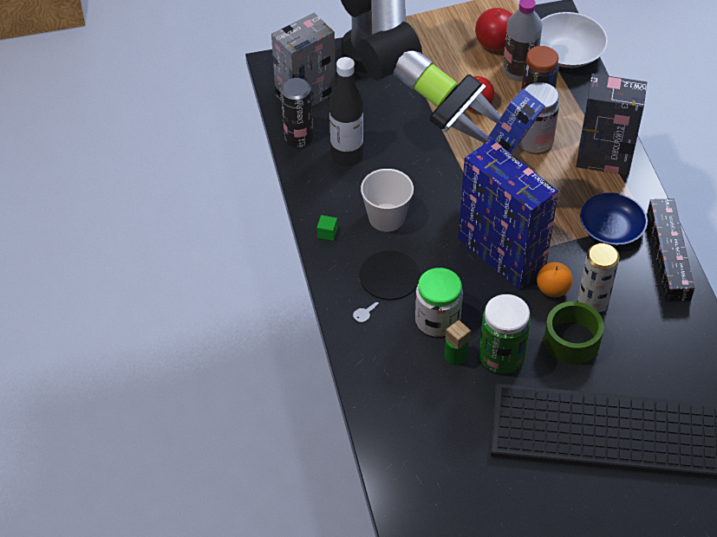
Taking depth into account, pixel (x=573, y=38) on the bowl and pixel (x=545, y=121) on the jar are 0.32 meters apart.
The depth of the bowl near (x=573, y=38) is 2.8 meters.
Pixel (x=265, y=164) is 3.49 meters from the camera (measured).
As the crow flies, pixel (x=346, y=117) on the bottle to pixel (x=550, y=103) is 0.36 meters.
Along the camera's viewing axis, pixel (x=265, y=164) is 3.49 meters out.
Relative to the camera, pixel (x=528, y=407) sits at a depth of 2.27 meters.
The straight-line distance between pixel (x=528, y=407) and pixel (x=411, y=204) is 0.47 meters.
